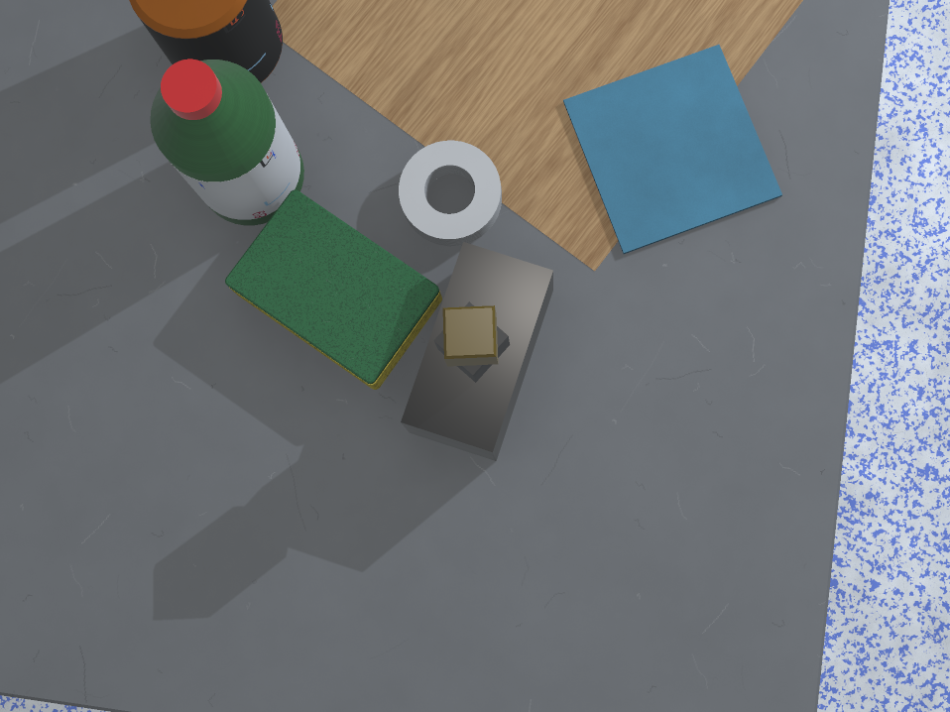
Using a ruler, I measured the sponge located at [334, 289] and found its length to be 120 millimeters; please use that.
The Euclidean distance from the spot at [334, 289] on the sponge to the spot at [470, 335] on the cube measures 132 millimeters.
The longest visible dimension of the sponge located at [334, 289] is 120 millimeters.
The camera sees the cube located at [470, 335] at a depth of 855 millimeters.
